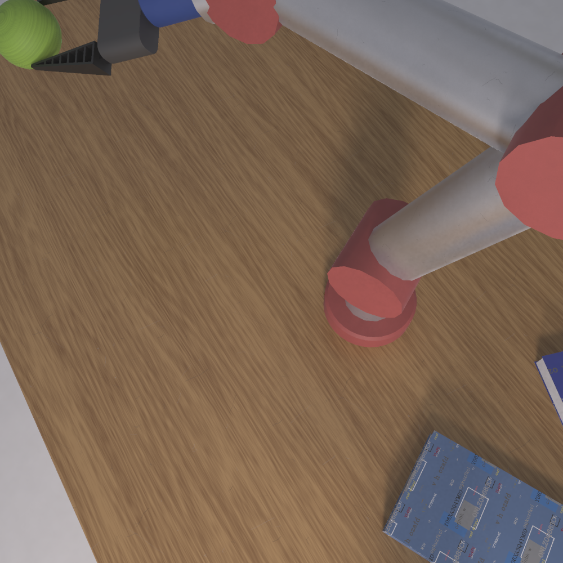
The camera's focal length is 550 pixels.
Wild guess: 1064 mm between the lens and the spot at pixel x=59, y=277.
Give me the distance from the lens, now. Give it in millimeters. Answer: 824
